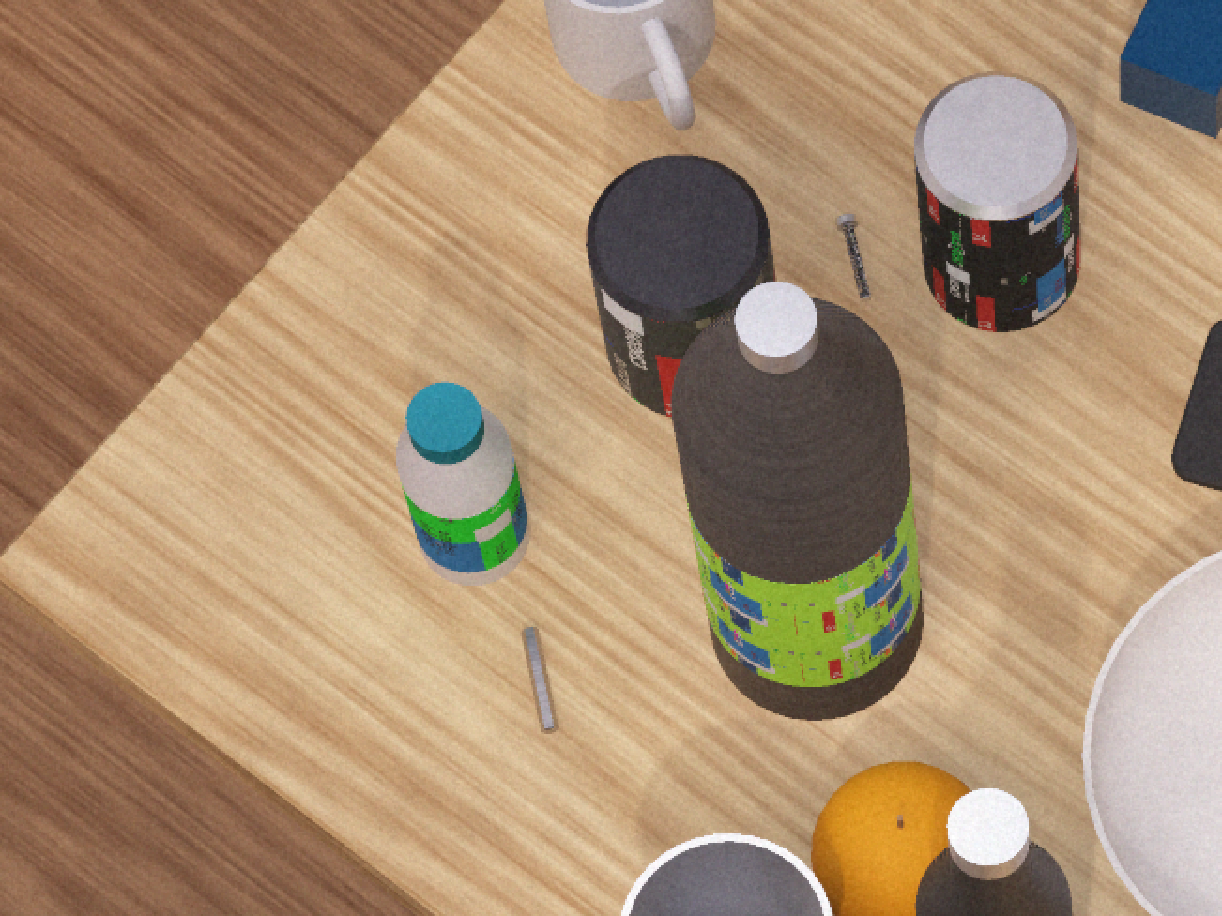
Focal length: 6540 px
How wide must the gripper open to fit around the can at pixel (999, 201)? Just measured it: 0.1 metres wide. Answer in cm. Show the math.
Actual size = 10.0 cm, as given
There's nothing to calculate: the width is 10.0 cm.
